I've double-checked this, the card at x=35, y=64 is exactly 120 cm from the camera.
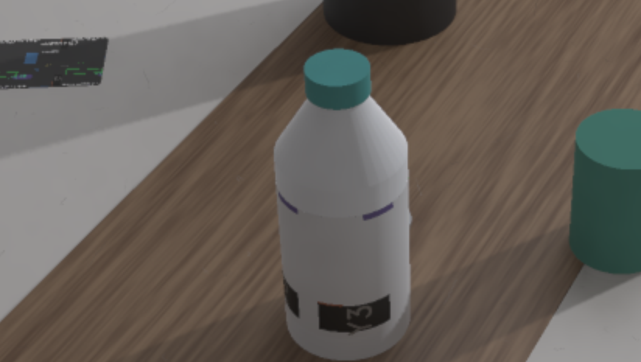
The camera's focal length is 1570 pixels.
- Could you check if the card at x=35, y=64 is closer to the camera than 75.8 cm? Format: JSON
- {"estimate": false}
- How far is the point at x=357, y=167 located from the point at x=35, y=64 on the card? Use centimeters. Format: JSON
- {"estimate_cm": 42.5}
